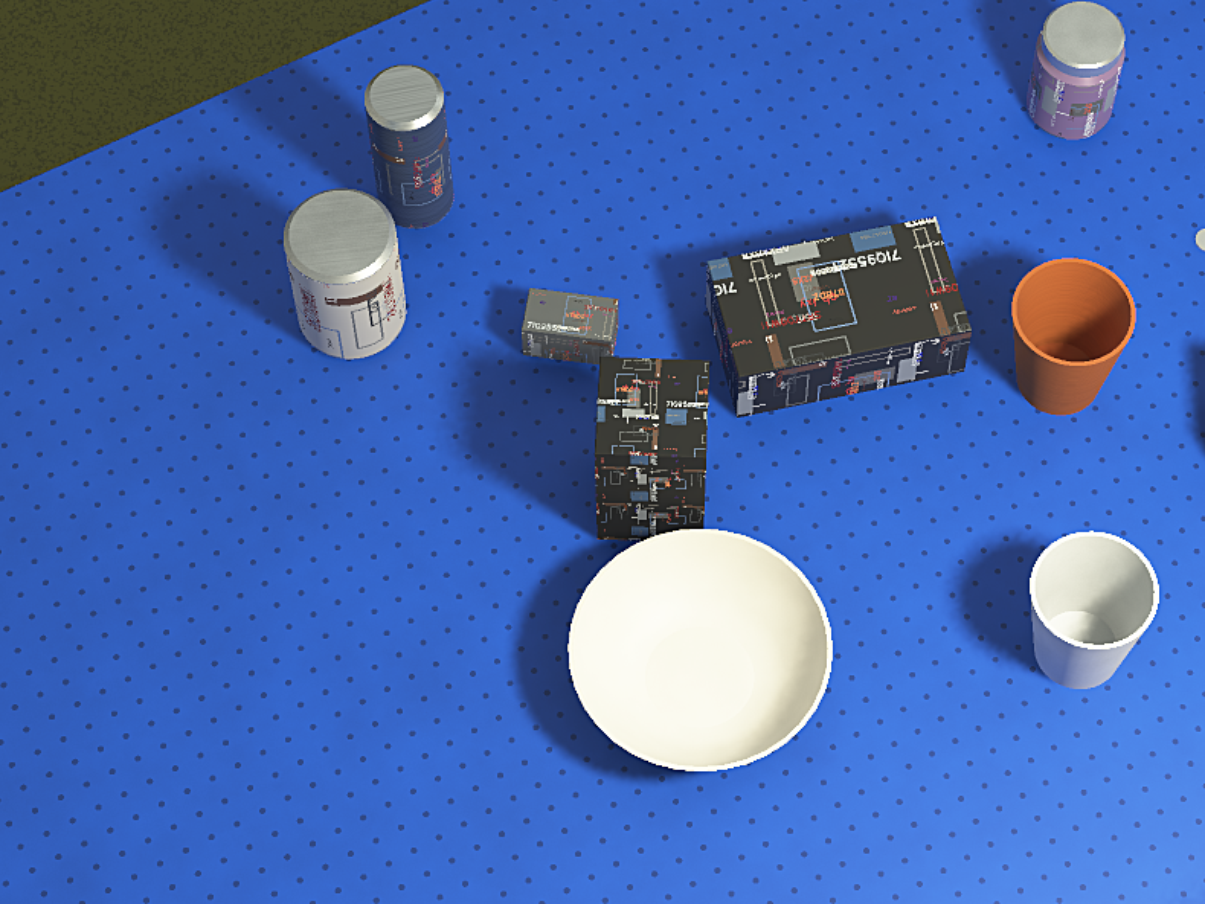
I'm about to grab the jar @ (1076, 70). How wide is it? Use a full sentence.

The jar @ (1076, 70) has a width of 0.06 metres.

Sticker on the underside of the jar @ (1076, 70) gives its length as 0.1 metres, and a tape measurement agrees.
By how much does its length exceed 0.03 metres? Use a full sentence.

Going by the figure you gave, it's 0.07 metres.

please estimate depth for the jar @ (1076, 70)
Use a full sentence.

The distance from the camera to the jar @ (1076, 70) is 2.18 metres.

